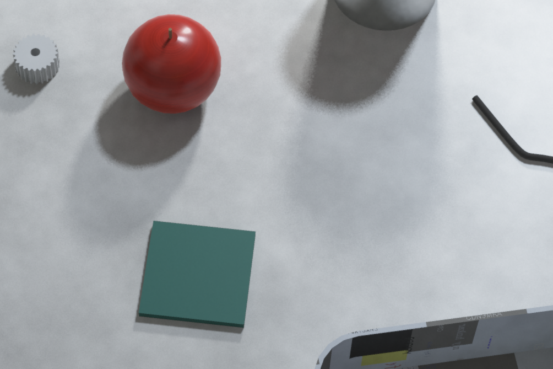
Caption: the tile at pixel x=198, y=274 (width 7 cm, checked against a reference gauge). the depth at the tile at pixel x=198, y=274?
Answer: 115 cm
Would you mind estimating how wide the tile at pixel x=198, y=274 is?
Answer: 7 cm
